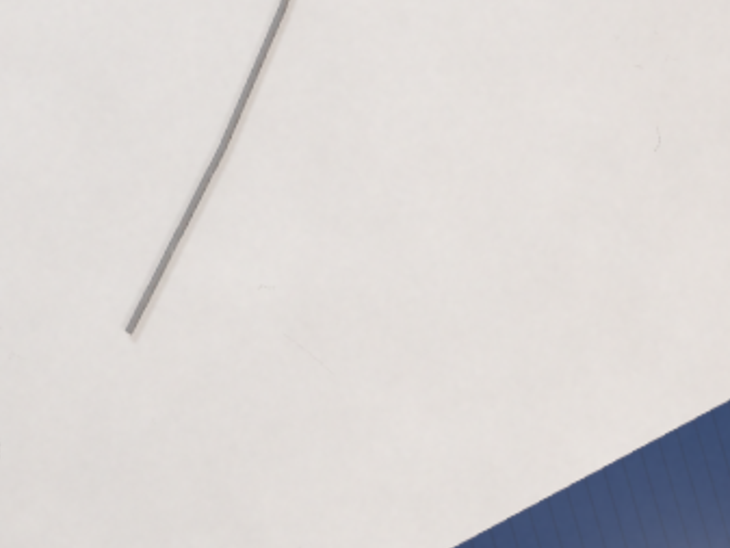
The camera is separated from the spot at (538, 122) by 0.4 m.
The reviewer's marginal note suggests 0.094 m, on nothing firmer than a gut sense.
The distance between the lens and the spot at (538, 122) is 0.4 m.
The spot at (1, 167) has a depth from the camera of 0.389 m.
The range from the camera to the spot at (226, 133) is 0.391 m.
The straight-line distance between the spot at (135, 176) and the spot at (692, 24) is 0.265 m.
